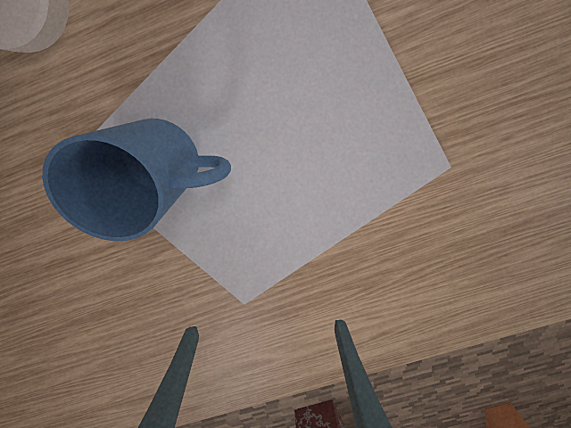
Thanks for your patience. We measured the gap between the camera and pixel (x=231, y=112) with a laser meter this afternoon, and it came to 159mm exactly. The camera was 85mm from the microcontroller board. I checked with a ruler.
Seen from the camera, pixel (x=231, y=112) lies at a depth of 159mm.
